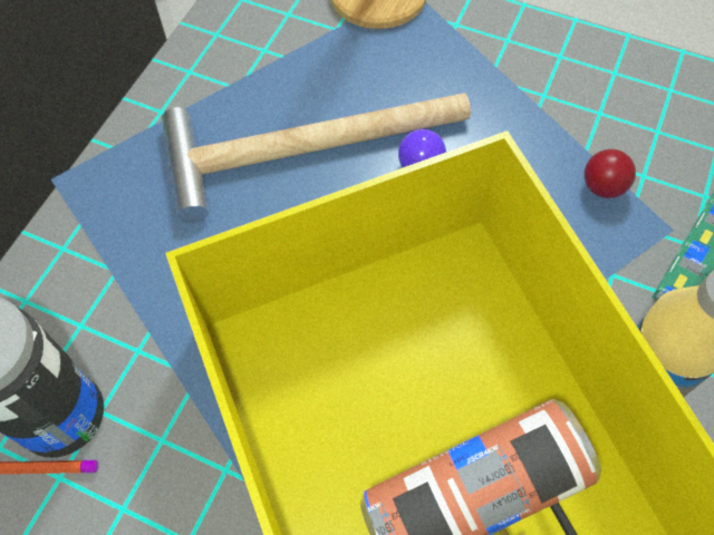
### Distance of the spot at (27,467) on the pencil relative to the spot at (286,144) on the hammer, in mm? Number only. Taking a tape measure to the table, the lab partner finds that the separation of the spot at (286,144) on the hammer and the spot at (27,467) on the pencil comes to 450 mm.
450

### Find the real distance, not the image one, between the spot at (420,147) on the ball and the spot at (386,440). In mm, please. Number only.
333

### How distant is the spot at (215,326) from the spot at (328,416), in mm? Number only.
160

